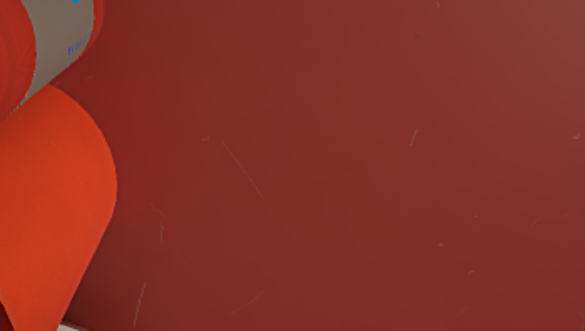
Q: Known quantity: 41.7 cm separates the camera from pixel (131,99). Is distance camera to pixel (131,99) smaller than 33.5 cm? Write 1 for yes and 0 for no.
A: 0
